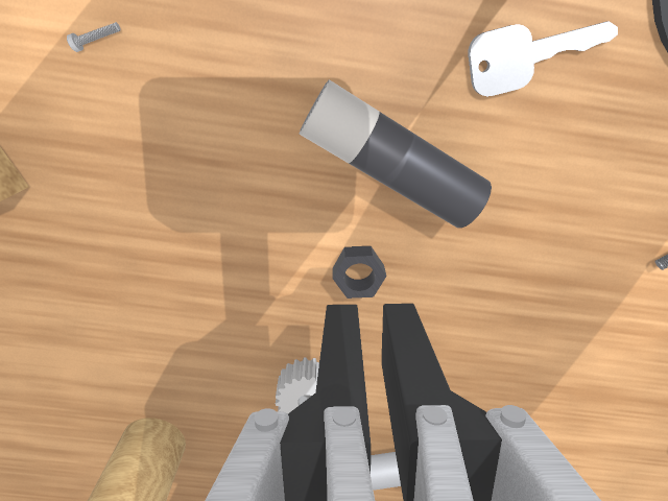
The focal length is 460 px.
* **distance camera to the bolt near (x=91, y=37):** 15.6 cm
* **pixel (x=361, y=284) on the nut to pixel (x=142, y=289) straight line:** 9.6 cm
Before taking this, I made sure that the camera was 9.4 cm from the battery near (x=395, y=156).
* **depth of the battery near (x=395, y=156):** 9.4 cm
